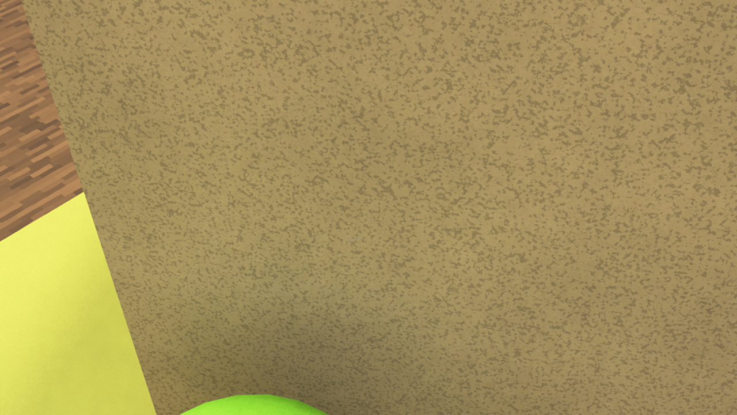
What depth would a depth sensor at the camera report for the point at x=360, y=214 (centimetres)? 21 centimetres
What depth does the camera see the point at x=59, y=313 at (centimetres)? 33.9 centimetres
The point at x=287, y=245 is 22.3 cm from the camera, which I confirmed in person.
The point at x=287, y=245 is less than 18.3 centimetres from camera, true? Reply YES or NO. NO
